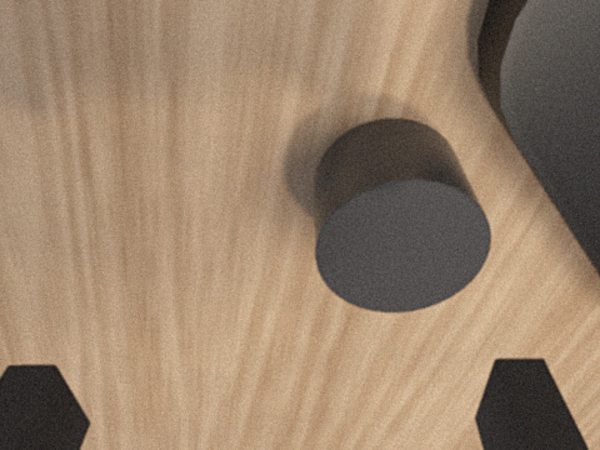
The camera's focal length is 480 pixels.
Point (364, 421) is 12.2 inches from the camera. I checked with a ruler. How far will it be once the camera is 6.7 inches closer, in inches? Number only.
5.5
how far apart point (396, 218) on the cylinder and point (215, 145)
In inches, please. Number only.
3.1
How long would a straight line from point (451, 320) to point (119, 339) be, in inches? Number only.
7
